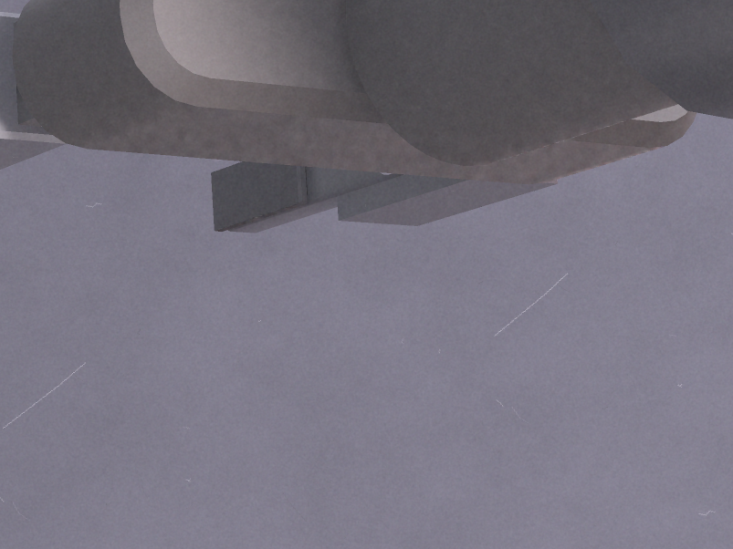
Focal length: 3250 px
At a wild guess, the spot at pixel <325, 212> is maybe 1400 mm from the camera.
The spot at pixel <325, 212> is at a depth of 1693 mm.
